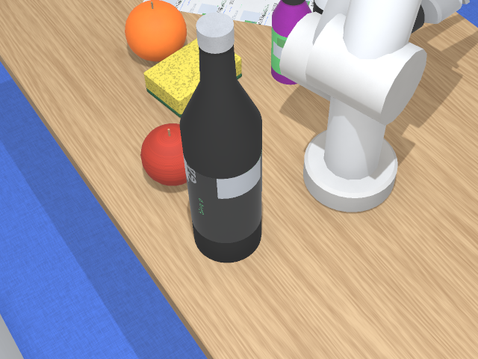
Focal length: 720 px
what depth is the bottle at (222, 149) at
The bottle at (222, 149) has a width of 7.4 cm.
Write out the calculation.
Real size ≈ 7.4 cm (your figure)
Edge pixels: (181, 137), (261, 137)
Size in the image = 261 − 181 = 80 px
Depth = focal length × real size / size in the image = 720 × 7.4 / 80 = 66.6 cm
